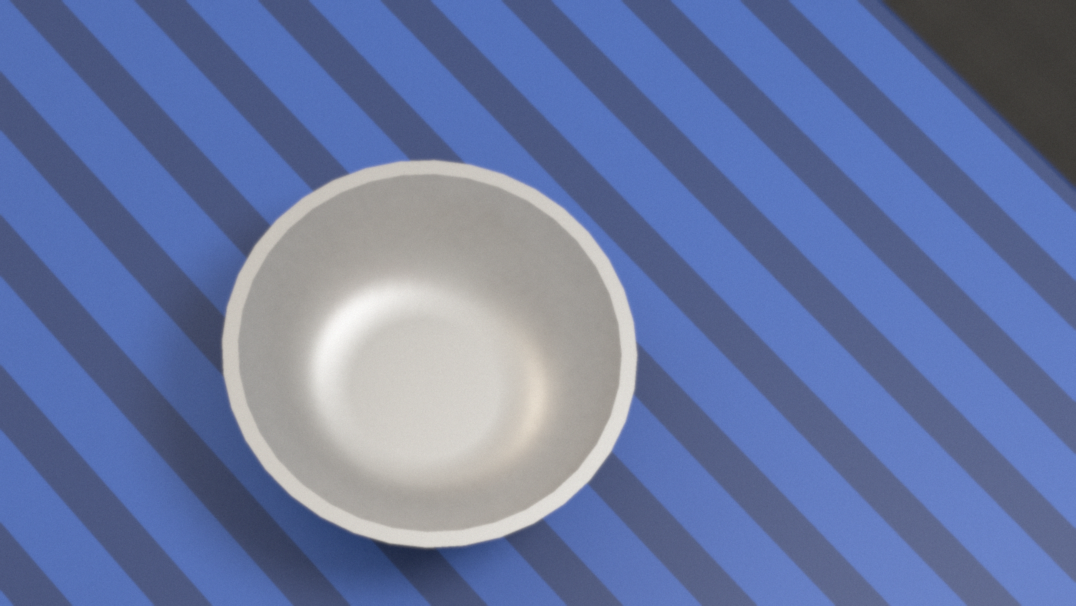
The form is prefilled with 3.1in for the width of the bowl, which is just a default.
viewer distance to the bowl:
20.1in
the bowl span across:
3.2in
